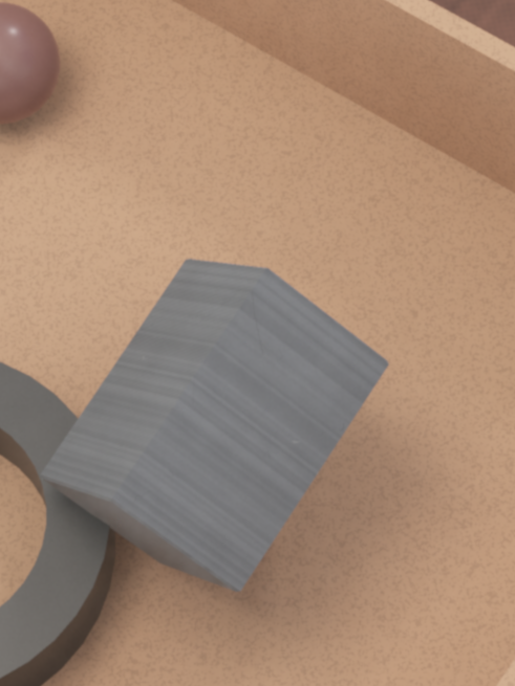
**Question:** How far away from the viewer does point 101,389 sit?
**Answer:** 921 mm

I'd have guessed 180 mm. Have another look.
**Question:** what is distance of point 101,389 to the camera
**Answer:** 921 mm

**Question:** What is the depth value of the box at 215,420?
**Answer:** 872 mm

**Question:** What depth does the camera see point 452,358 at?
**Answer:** 971 mm

